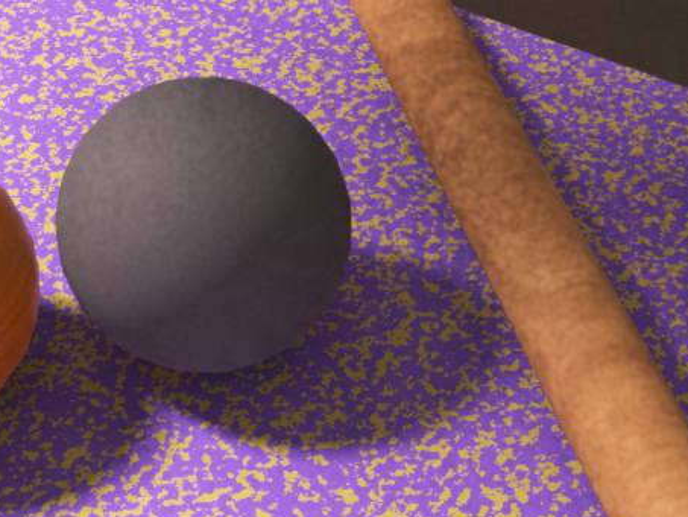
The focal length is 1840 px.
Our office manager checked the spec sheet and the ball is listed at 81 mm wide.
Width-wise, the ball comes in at 81 mm.
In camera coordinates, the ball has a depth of 479 mm.
